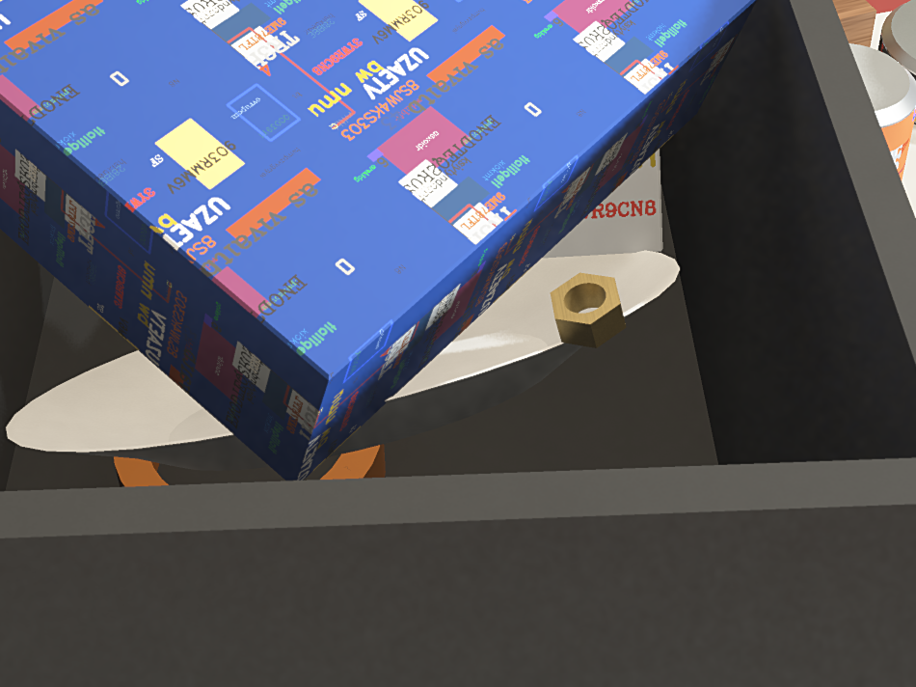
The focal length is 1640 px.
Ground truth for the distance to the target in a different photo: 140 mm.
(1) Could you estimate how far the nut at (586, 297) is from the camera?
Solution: approximately 480 mm
